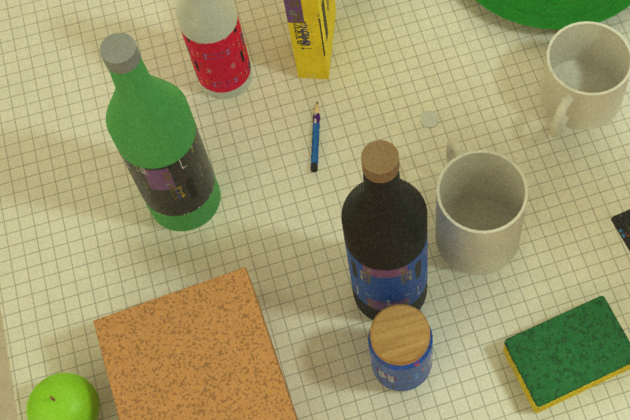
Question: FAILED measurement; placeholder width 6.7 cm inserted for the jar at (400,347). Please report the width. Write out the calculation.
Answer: Distance ≈ 105.6 cm
Edge pixels: (369, 347), (432, 347)
Size in the image = 432 - 369 = 63 px
Focal length ≈ 1160 px
Actual size = distance · size in the image / focal length = 105.6 · 63 / 1160 = 5.7 cm
